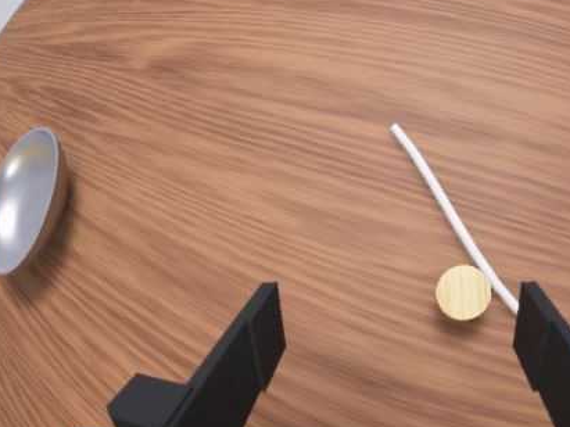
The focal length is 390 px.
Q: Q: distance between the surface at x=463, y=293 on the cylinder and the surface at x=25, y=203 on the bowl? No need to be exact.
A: Roughly 44 centimetres in a straight line.
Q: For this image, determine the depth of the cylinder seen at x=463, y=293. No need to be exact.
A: About 18 centimetres.
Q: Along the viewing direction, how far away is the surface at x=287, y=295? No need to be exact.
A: Approximately 24 centimetres.
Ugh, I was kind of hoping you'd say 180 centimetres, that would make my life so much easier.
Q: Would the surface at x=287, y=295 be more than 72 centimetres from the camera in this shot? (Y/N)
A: N.
